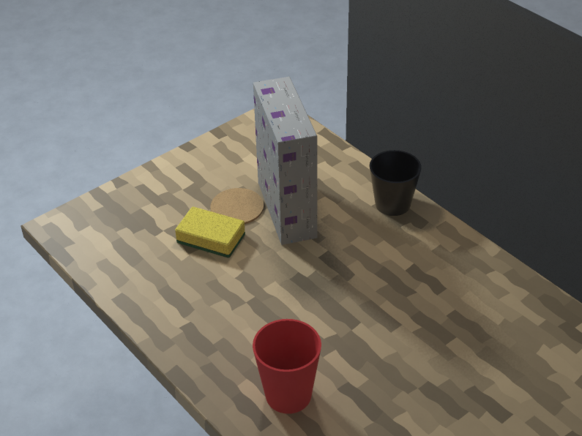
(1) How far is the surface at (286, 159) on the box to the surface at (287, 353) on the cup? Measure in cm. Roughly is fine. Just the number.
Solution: 29
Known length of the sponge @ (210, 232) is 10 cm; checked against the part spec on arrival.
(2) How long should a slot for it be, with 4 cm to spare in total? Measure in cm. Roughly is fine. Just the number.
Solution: 14
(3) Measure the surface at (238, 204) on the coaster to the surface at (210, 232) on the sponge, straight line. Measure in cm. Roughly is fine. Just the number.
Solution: 10
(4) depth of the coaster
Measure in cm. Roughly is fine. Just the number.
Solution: 164
